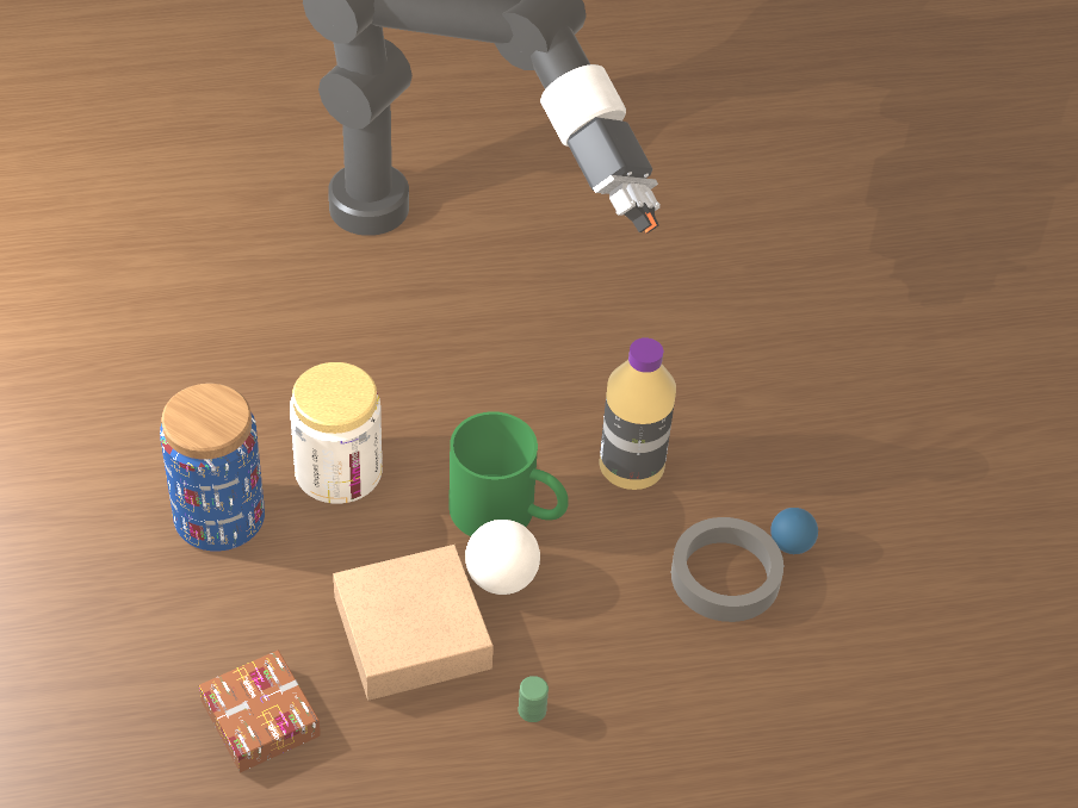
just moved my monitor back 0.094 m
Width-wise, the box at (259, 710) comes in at 0.08 m.
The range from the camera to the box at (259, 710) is 1.64 m.
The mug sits 1.82 m from the camera.
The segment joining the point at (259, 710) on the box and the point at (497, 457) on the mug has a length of 0.34 m.
